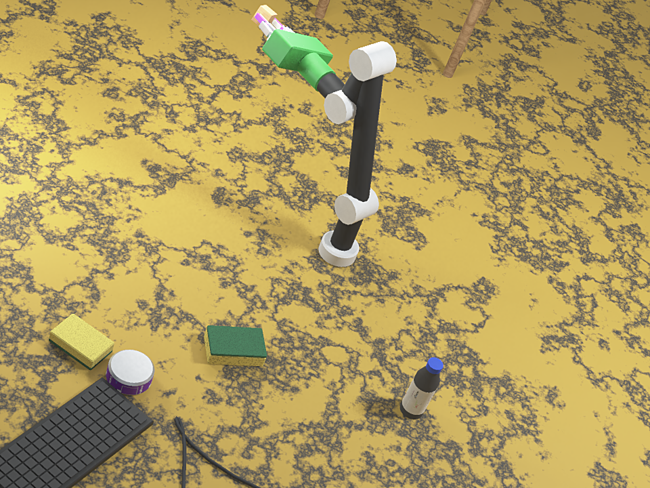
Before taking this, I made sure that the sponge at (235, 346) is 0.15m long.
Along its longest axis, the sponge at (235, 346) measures 0.15m.
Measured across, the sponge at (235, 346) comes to 0.1m.
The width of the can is 0.11m.
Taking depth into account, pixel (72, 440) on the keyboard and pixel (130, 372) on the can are 0.23m apart.
